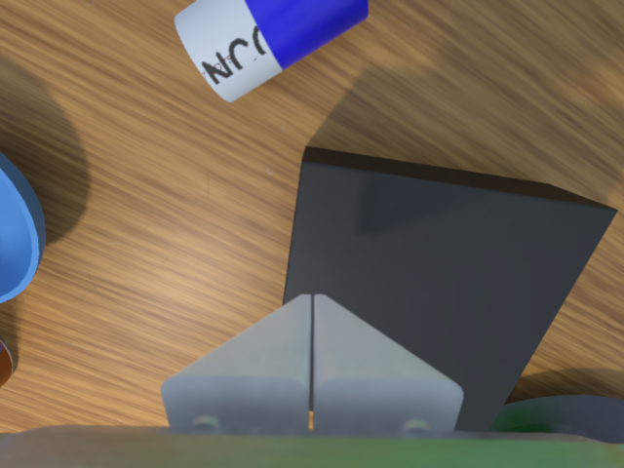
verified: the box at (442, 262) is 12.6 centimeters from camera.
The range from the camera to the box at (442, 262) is 12.6 centimeters.
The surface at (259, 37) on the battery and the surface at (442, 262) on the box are 10.7 centimeters apart.
